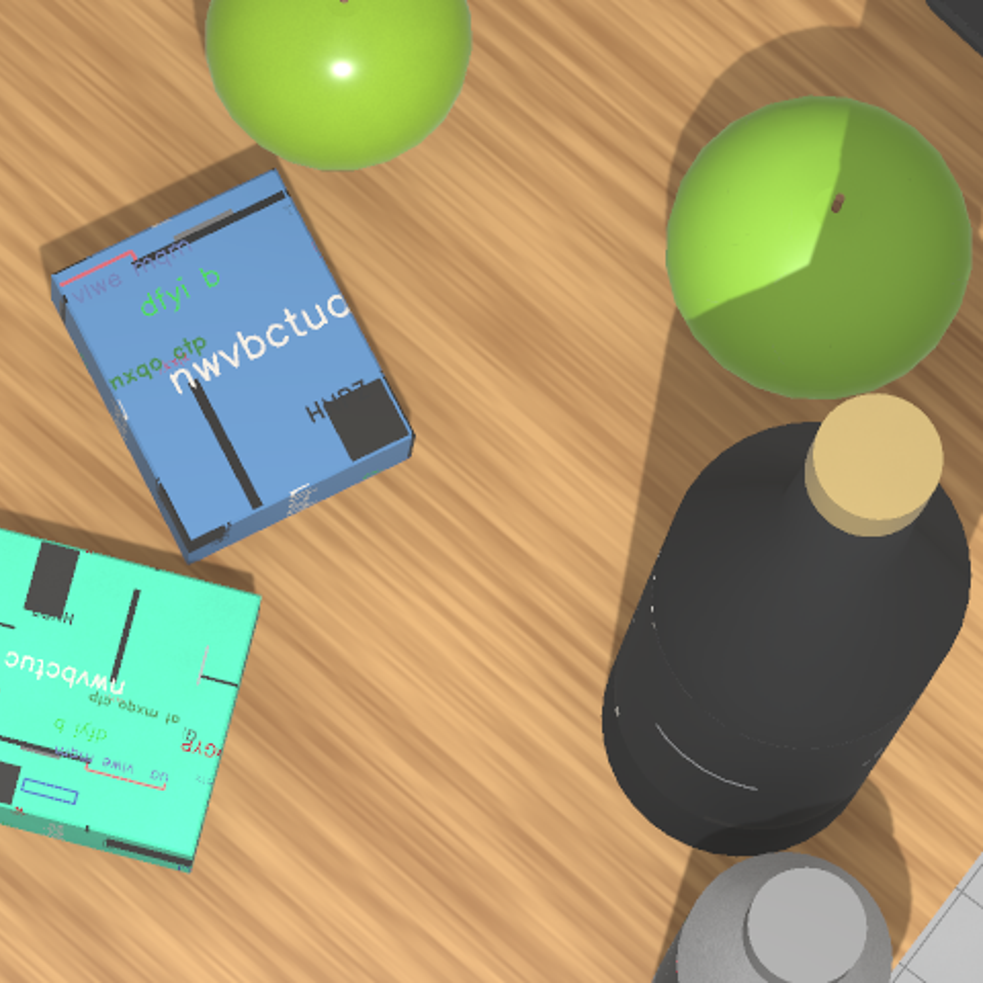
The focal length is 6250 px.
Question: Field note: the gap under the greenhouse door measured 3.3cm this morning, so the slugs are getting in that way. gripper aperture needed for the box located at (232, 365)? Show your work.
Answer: Distance from the camera ≈ 172.8 cm
Edge pixels: (115, 425), (347, 306)
Apparent span = √((347 - 115)² + (425 - 306)²) = 261 px
Actual span = distance from the camera · apparent span / focal length = 172.8 · 261 / 6250 = 7.2 cm
